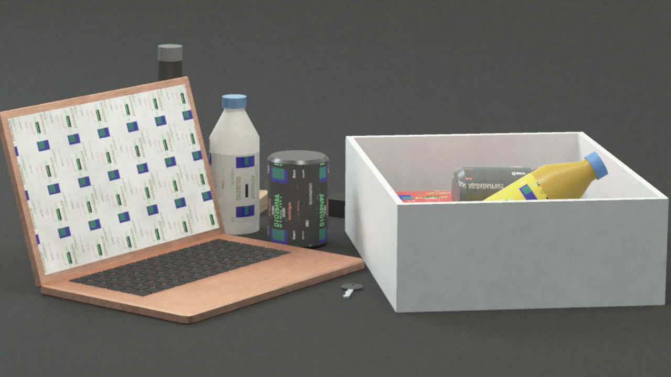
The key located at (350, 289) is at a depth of 267cm.
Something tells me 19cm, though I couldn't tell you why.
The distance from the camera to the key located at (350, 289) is 267cm.
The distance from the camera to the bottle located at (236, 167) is 293cm.
